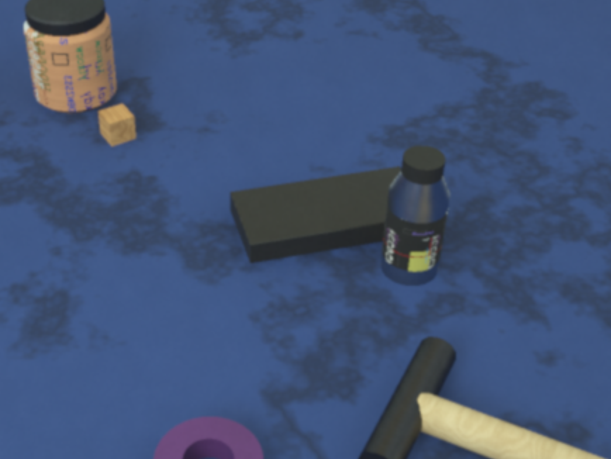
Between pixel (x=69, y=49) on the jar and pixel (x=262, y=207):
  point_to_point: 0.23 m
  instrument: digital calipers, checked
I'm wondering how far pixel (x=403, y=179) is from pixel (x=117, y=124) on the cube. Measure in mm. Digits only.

278

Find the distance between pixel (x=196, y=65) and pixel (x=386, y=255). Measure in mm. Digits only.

334

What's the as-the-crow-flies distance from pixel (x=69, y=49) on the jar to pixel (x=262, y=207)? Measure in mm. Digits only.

230

